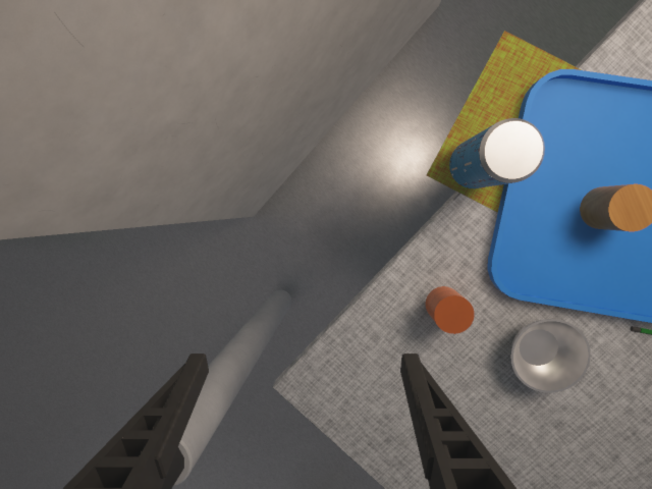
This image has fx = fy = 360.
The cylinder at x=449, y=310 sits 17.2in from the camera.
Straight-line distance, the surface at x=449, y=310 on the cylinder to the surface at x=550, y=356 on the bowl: 6.7in.
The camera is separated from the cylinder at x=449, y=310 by 17.2in.
